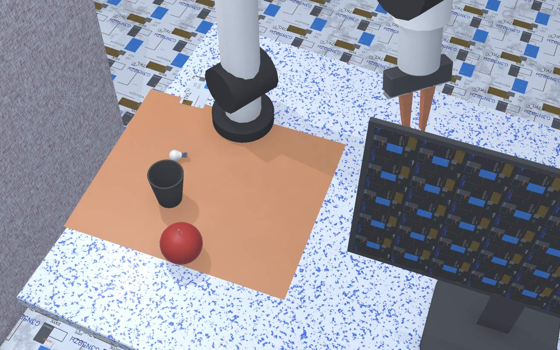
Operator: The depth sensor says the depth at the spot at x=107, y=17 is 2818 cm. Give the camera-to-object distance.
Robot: Roughly 2818 mm. The 2818 cm figure must have the wrong number or unit.
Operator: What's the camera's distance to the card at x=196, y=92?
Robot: 1602 mm
